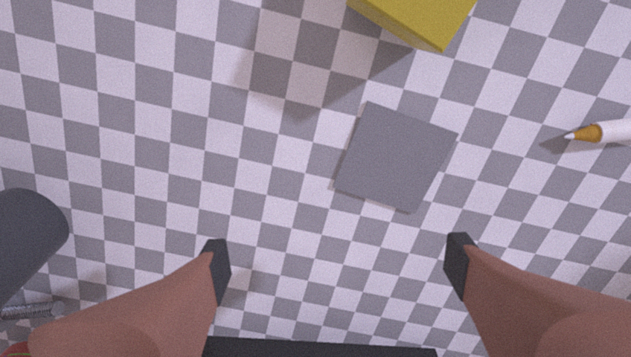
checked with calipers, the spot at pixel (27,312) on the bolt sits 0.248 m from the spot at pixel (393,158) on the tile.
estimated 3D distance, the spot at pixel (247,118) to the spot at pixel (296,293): 0.12 m.
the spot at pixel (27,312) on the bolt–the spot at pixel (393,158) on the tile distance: 0.248 m.
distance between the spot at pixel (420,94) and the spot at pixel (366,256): 0.101 m.
